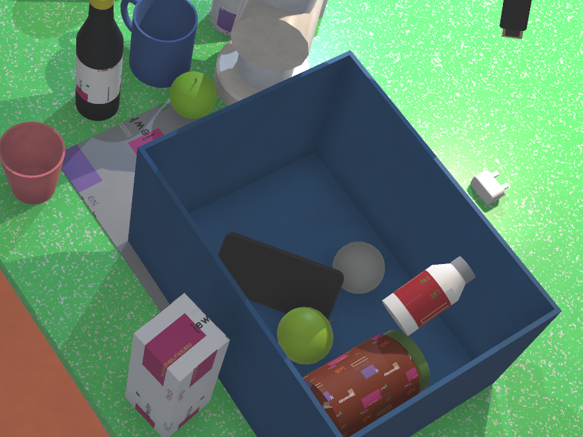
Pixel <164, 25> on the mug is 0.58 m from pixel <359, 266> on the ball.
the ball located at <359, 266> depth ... 1.712 m.
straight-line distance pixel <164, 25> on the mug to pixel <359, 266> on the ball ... 0.58 m.
